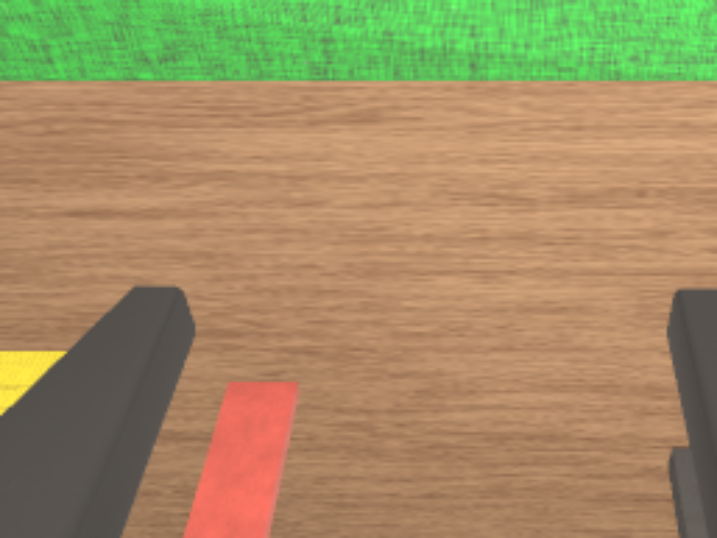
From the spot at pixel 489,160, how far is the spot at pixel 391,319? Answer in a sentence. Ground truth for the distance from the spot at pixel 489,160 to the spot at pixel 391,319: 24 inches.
I get 24 inches.

